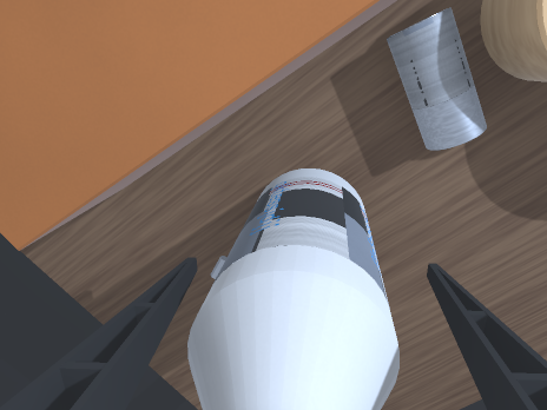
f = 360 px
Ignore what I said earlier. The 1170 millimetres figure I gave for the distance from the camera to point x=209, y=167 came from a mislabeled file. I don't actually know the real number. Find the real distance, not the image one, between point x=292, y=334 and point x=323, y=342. 7 millimetres
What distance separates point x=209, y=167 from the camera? 187 millimetres
